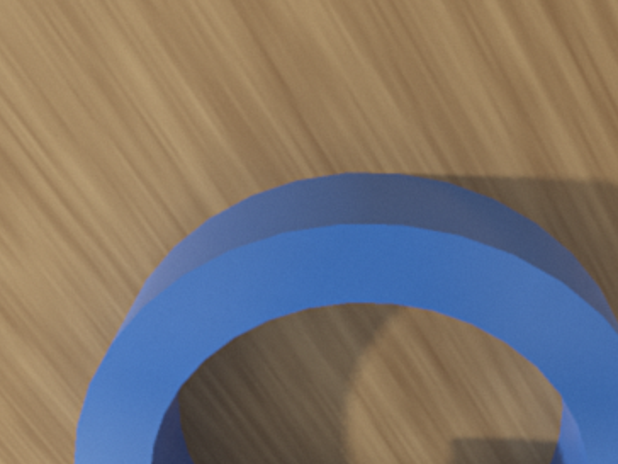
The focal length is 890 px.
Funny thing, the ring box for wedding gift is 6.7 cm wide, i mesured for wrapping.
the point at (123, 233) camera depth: 16.4 cm
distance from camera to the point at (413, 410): 17.5 cm
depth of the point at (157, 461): 16 cm
